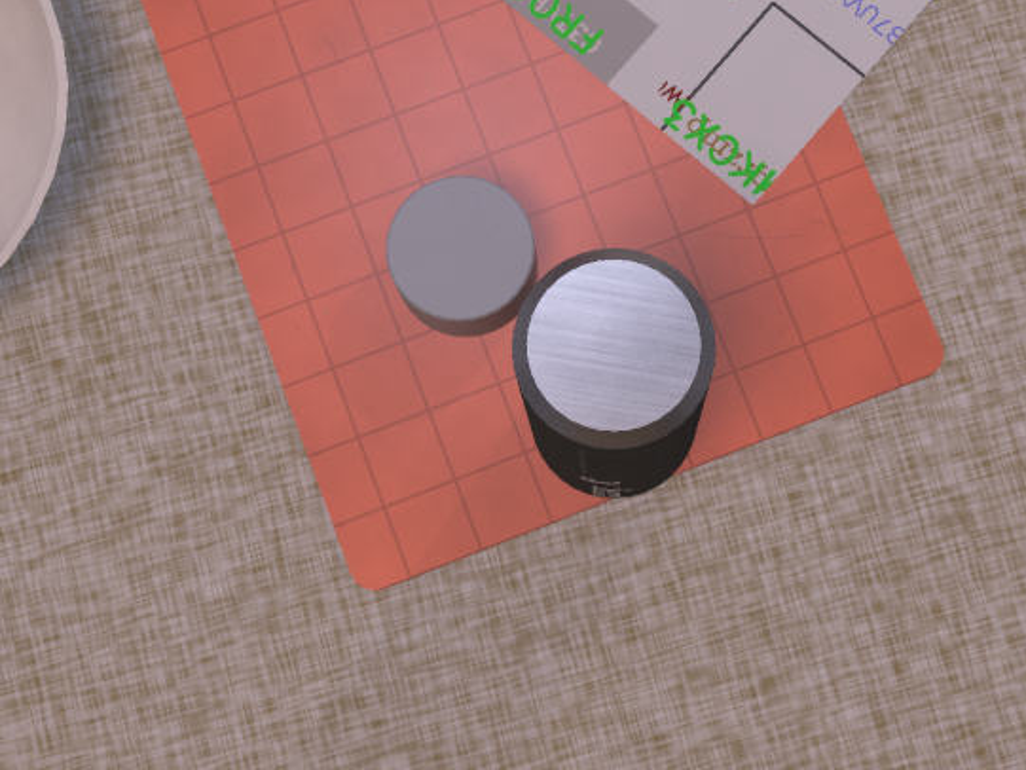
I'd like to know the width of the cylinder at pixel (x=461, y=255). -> My estimate is 4.5 cm.
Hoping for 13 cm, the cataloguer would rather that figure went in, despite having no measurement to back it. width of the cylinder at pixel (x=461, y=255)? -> 4.5 cm wide.
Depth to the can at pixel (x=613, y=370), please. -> Estimated at 54.3 cm.
